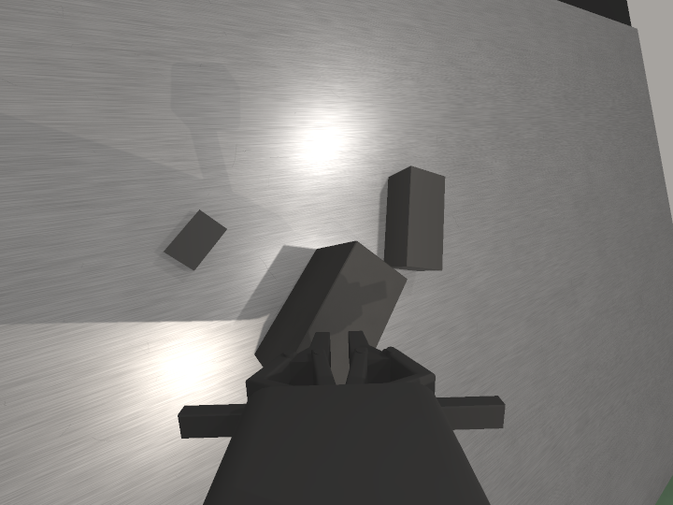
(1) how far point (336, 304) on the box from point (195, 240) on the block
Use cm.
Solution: Around 12.6 cm
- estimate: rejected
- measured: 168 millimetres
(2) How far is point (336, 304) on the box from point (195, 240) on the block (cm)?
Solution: 16.8 cm
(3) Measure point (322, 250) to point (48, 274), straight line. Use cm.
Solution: Around 27.2 cm
